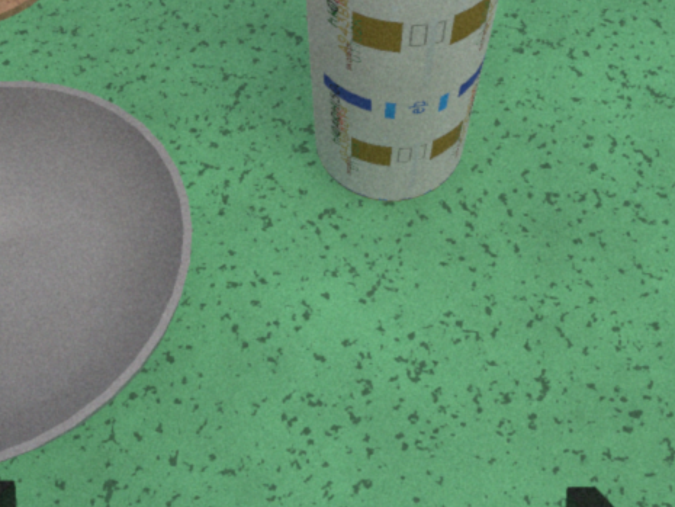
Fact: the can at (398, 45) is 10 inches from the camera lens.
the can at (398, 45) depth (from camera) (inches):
10
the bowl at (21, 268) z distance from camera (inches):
13
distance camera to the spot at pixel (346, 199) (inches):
14
